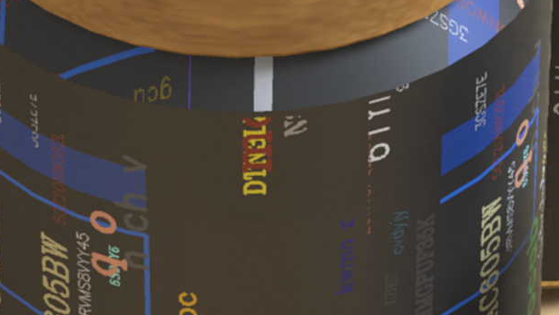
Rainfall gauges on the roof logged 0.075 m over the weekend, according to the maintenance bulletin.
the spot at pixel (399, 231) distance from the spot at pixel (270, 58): 0.036 m
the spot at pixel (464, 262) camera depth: 0.747 m
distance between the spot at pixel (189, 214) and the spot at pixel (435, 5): 0.045 m
